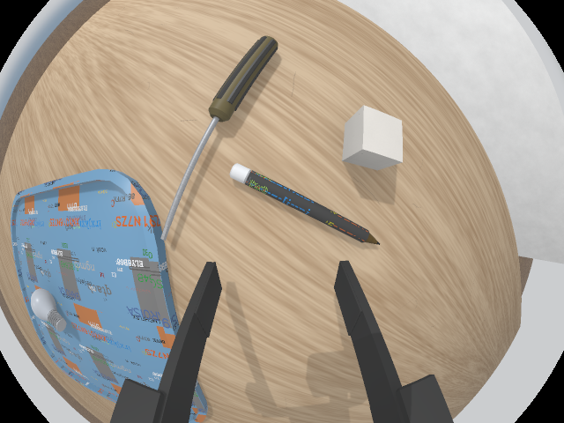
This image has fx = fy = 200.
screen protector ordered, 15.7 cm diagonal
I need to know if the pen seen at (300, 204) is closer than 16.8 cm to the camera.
yes
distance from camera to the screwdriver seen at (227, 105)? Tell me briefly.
The screwdriver seen at (227, 105) is at a depth of 9.9 cm.
